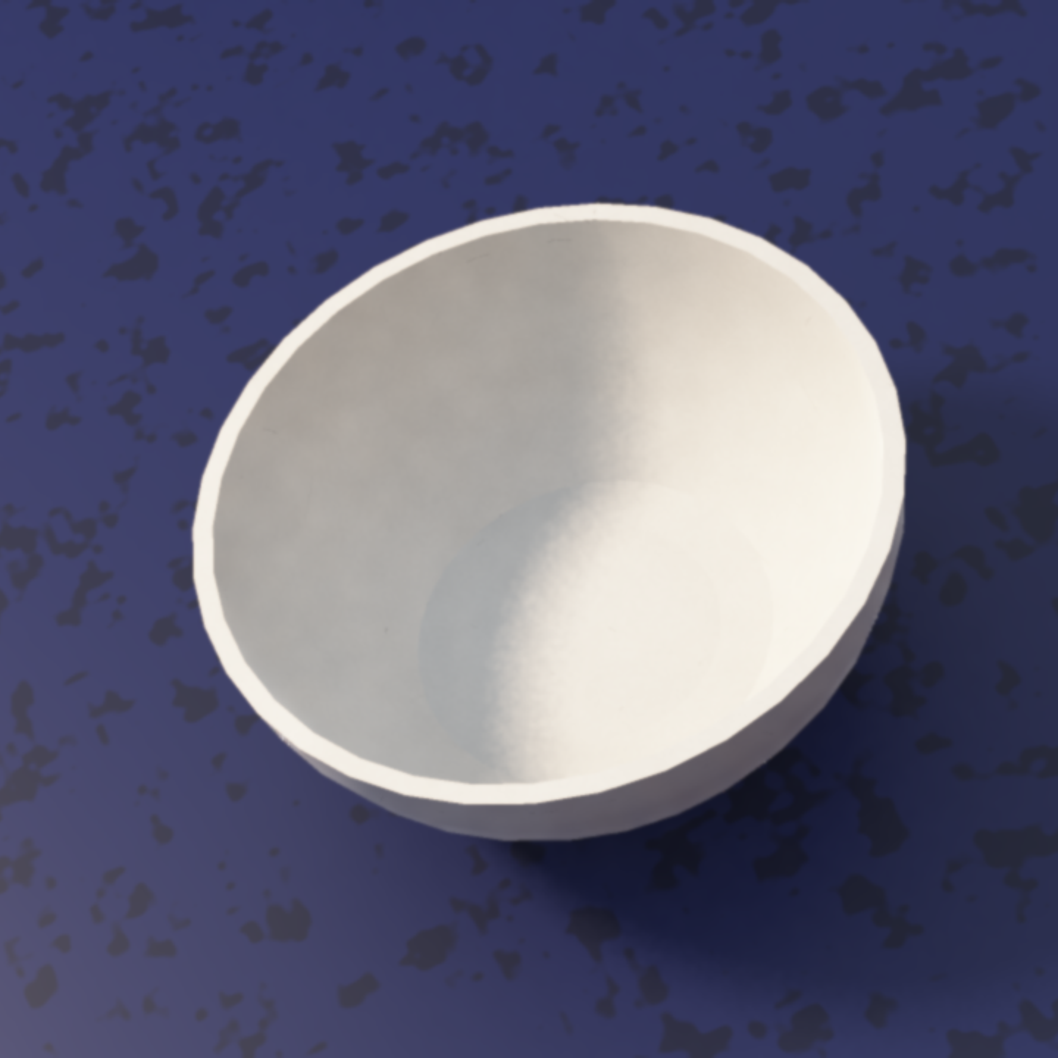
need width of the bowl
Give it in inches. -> 4.1 inches
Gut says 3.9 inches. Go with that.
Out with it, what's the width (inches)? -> 4.1 inches
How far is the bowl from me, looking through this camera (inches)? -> 18.9 inches
